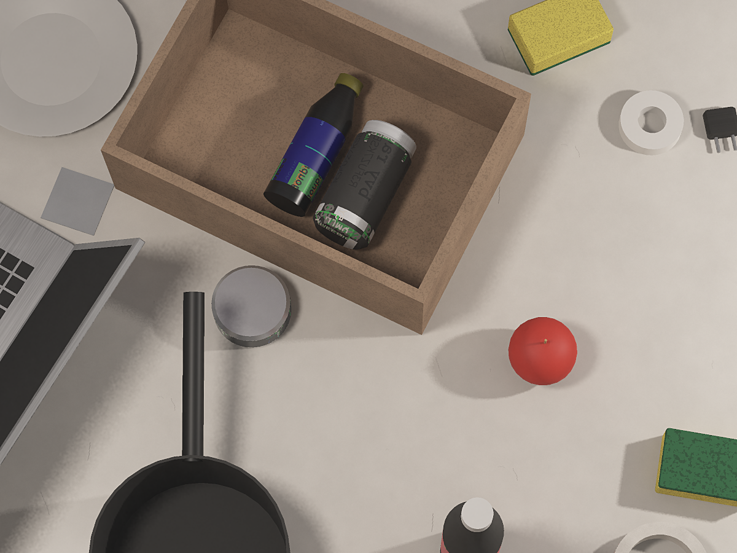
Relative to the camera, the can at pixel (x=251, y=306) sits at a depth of 7.1ft.
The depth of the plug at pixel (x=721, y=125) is 7.3ft.
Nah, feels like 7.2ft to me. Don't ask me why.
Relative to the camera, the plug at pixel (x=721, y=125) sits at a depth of 7.3ft.
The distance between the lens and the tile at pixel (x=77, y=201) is 7.3ft.
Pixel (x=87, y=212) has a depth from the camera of 7.3ft.
